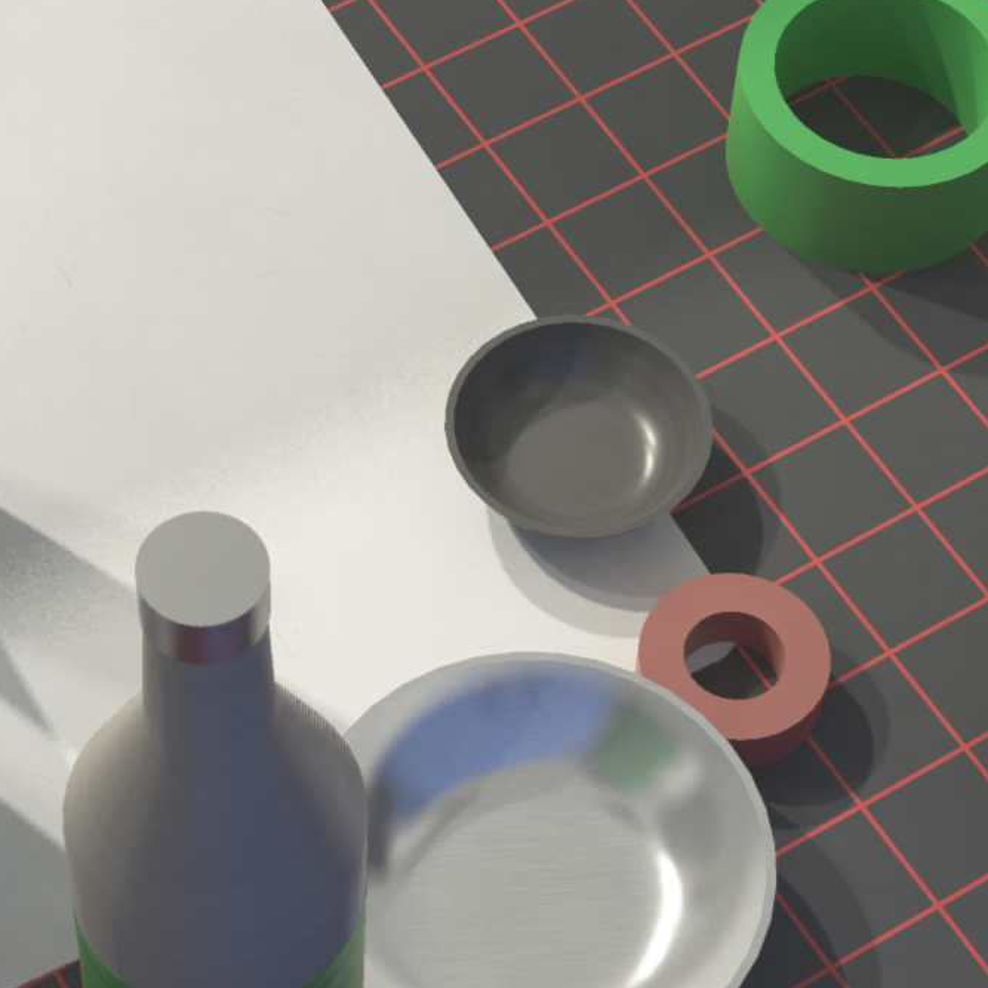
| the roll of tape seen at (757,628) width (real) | 62 mm |
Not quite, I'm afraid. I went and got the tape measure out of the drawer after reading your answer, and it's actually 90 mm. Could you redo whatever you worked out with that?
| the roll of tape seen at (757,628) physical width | 90 mm |
